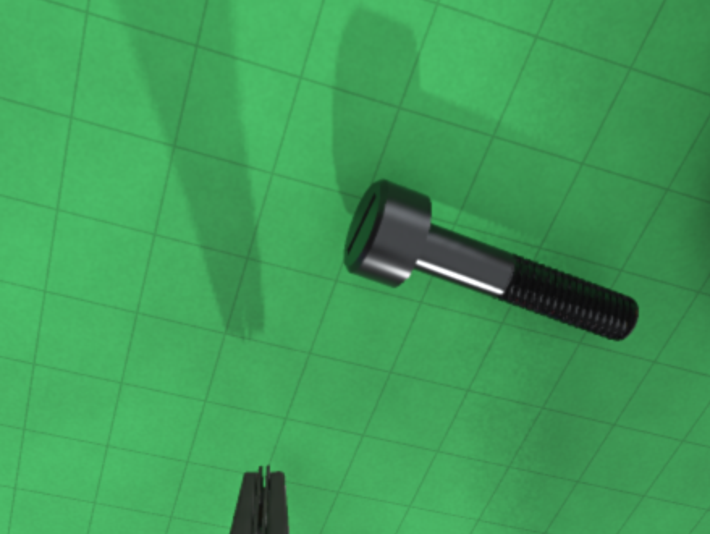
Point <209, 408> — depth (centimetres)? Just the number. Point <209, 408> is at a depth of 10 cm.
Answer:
10
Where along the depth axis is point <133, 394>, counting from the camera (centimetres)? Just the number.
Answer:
9.8
